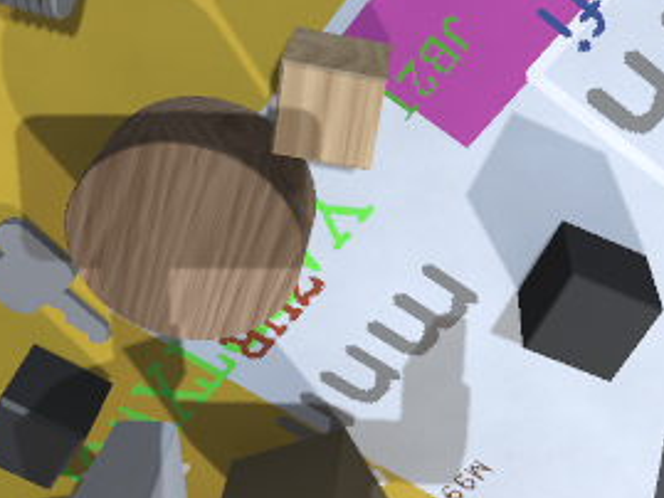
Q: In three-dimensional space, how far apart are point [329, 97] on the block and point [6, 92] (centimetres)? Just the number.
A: 8.5
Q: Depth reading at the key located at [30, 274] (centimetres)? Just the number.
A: 25.8
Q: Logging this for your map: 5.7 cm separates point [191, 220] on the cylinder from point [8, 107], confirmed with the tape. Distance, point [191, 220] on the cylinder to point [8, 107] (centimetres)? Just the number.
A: 5.7
